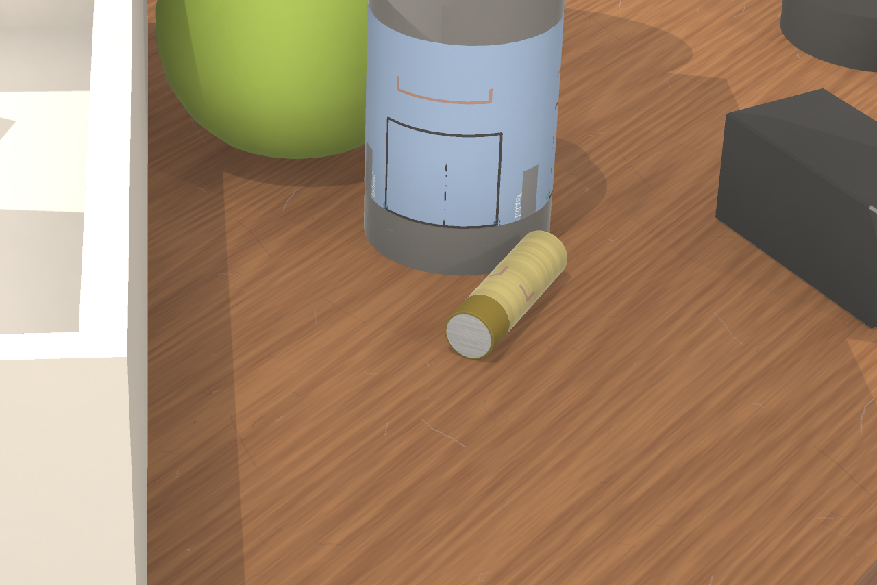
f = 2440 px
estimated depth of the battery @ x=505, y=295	25.4 in
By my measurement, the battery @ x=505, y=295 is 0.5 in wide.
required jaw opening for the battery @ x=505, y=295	0.5 in
